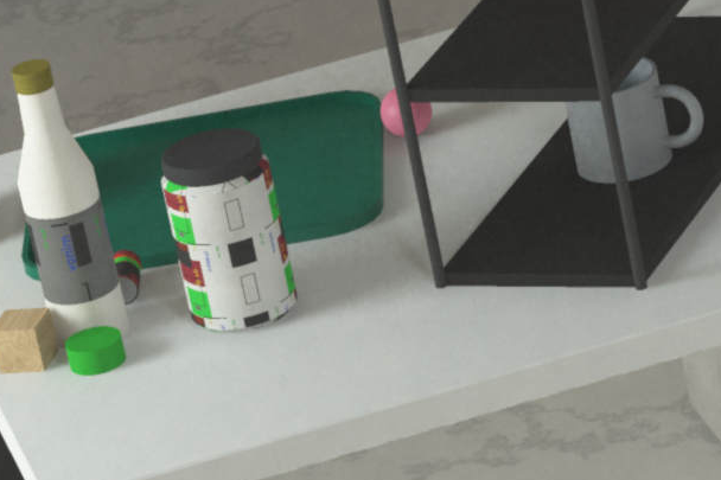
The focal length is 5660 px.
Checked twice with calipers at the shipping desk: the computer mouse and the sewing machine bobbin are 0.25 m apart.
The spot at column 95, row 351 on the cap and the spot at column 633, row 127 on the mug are 0.47 m apart.
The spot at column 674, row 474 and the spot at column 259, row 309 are 1.7 m apart.
